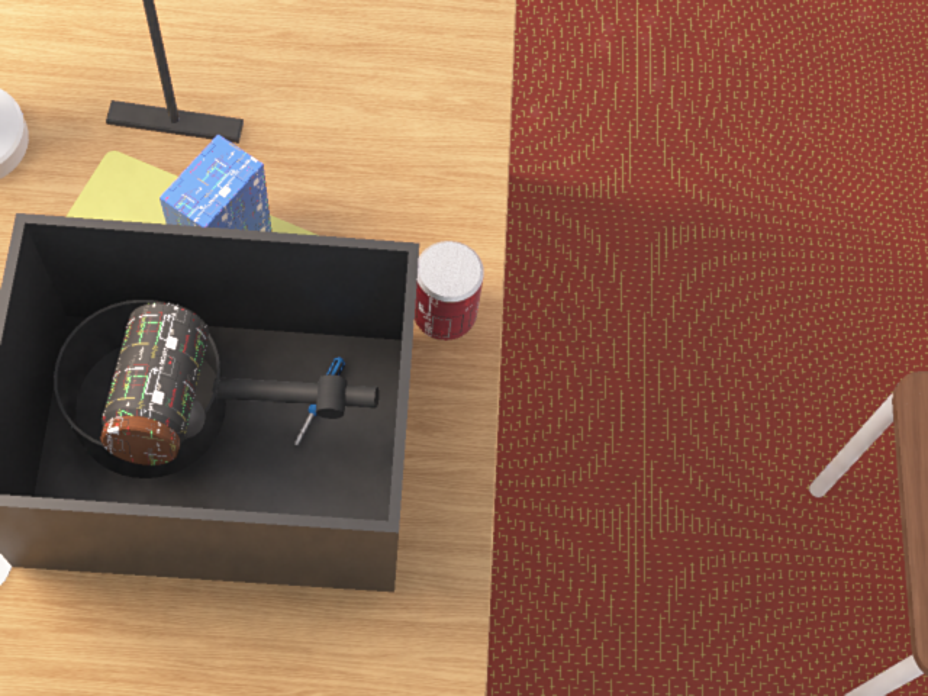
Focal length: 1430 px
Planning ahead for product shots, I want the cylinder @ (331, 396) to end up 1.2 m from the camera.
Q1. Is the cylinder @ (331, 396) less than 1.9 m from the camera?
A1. yes

